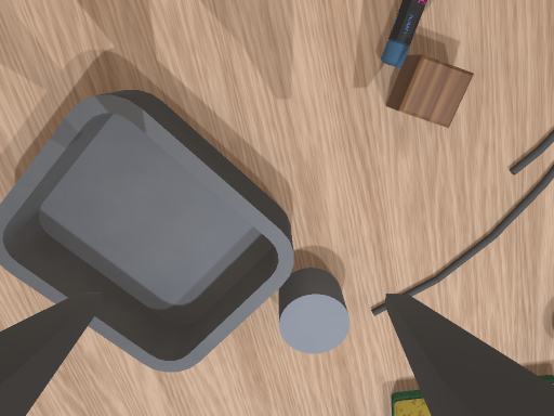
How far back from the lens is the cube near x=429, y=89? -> 17.1 cm
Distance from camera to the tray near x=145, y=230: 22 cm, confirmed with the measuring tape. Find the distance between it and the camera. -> 22 cm
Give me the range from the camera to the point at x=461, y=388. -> 7.7 cm
